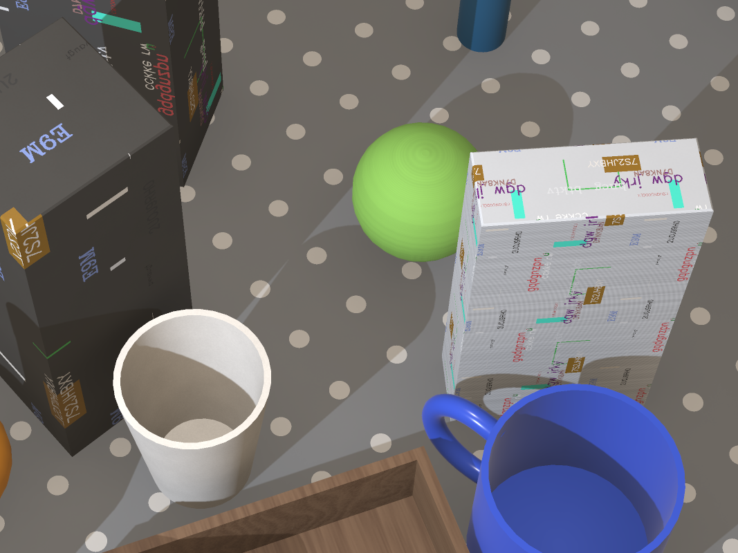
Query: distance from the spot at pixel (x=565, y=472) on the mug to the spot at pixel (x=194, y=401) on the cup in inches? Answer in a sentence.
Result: The distance from the spot at pixel (x=565, y=472) on the mug to the spot at pixel (x=194, y=401) on the cup is 6.8 in.
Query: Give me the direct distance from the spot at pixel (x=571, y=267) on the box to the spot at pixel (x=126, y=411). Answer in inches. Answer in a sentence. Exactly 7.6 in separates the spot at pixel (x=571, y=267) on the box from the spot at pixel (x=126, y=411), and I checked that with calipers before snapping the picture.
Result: Measured in 3D, the distance from the spot at pixel (x=571, y=267) on the box to the spot at pixel (x=126, y=411) is 7.6 in.
